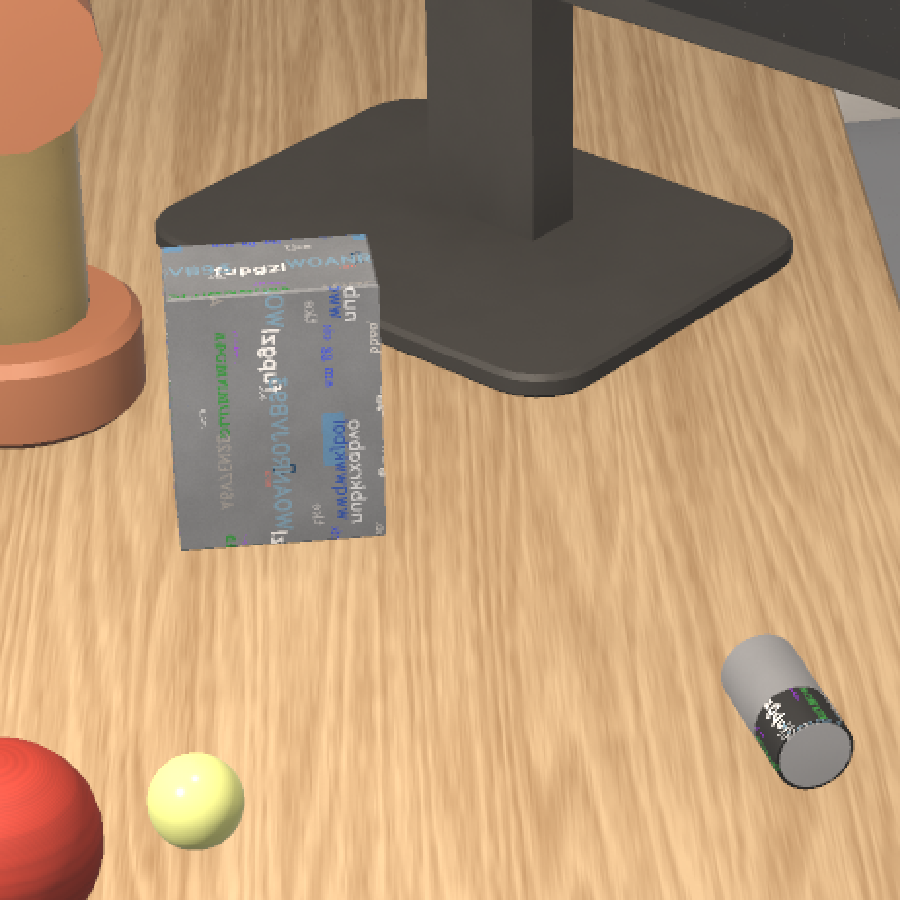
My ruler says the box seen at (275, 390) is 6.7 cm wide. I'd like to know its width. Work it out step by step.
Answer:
Real size ≈ 6.7 cm, as given
No estimate is needed, so the answer is 6.7 cm.
